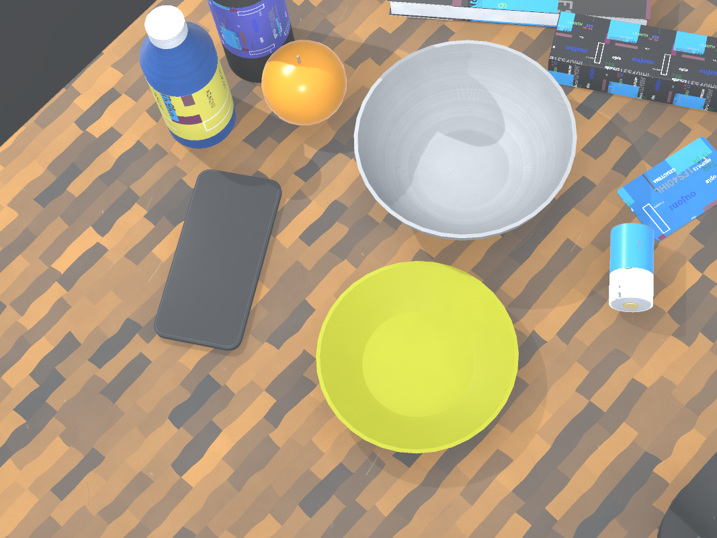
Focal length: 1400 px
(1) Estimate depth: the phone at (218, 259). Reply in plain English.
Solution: Close to 1.118 meters.
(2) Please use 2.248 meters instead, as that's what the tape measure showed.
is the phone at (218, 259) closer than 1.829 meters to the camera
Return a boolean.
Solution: False
